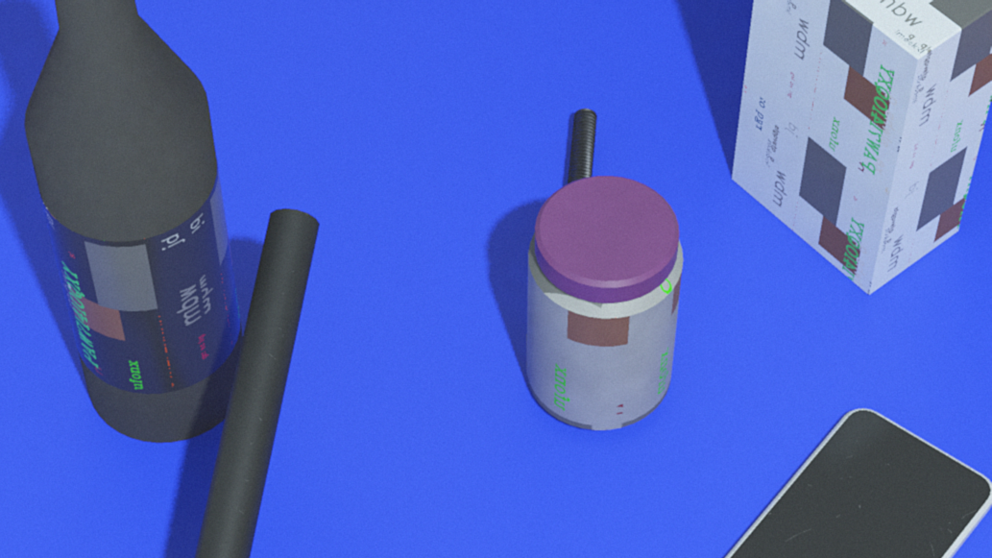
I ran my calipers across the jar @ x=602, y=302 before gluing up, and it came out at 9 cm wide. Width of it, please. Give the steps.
Physical span = 9.0 cm (from the question)
So the width is 9.0 cm.
